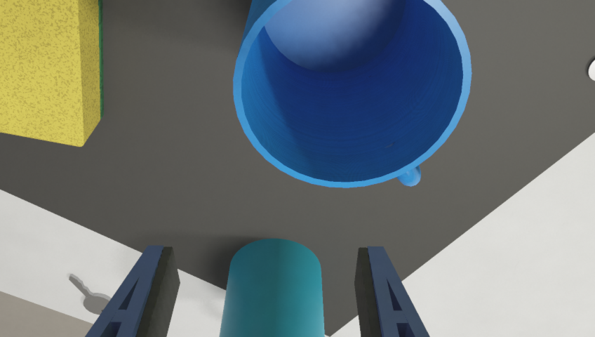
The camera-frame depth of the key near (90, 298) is 41.8 centimeters.
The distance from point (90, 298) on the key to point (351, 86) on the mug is 31.1 centimeters.
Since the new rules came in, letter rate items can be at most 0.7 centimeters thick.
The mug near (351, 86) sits 26.8 centimeters from the camera.
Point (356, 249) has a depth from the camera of 38.4 centimeters.
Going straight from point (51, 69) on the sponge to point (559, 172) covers 34.1 centimeters.
